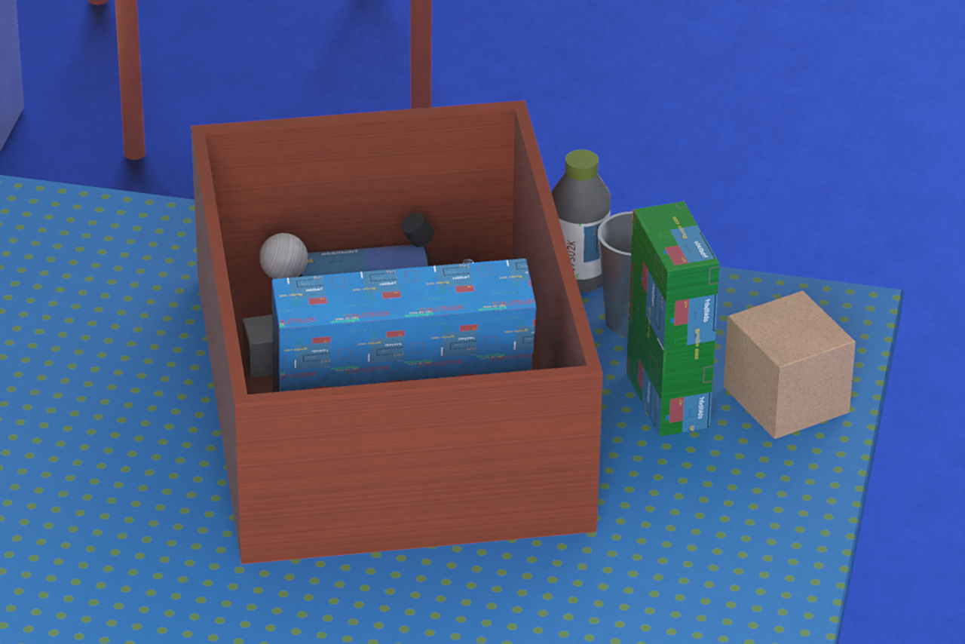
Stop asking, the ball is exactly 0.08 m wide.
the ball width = 0.08 m
